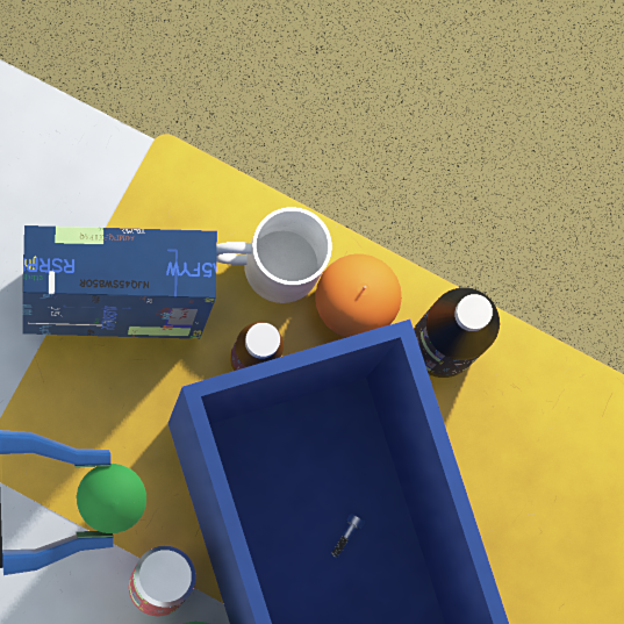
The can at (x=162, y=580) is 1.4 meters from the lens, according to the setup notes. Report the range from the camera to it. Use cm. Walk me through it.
Depth ≈ 140.0 cm (as stated)
There's nothing to calculate: the depth is 140.0 cm.
